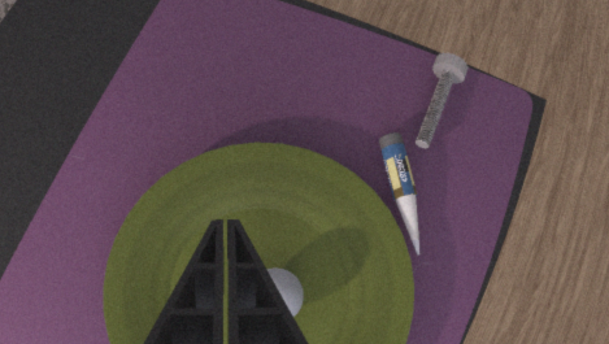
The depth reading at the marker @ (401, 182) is 0.397 metres.
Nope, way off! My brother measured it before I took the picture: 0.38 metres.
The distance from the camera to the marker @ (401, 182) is 0.38 metres.
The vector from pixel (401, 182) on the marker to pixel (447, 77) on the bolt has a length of 0.094 metres.
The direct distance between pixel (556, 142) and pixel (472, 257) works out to 1.007 metres.
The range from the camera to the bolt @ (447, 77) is 0.404 metres.
